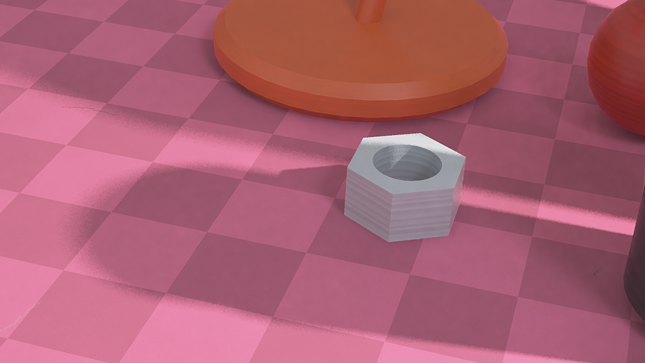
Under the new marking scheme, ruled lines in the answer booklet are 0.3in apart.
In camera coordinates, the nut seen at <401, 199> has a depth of 15.1in.
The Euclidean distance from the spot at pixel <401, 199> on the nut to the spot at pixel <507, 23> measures 7.9in.
